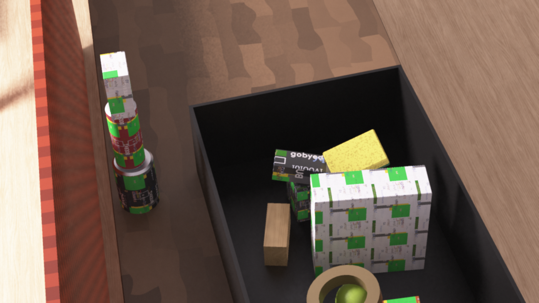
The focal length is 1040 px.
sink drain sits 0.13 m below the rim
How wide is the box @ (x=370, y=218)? 0.19 m
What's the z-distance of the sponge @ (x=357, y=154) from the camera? 1.78 m
